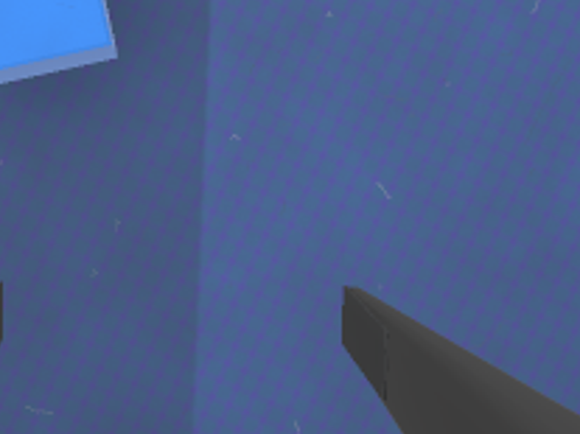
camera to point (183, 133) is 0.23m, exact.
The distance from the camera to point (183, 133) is 0.23m.
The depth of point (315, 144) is 0.24m.
